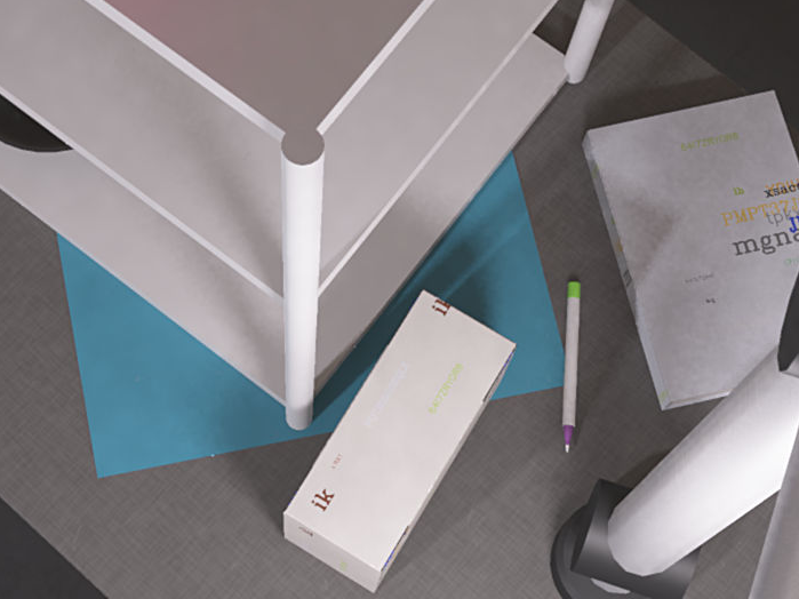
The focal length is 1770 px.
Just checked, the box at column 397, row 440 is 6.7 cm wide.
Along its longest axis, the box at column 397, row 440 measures 17.4 cm.
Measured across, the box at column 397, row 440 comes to 6.7 cm.
